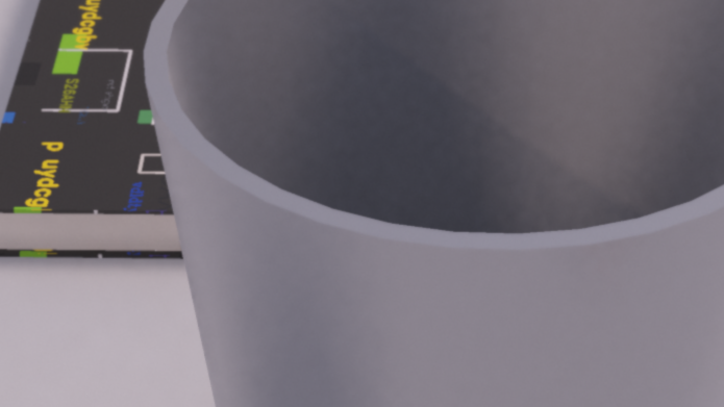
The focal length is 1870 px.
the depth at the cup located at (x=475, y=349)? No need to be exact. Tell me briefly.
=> 9 in, roughly.
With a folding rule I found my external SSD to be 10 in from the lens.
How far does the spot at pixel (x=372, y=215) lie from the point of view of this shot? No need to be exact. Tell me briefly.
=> The camera is 12 in from the spot at pixel (x=372, y=215).
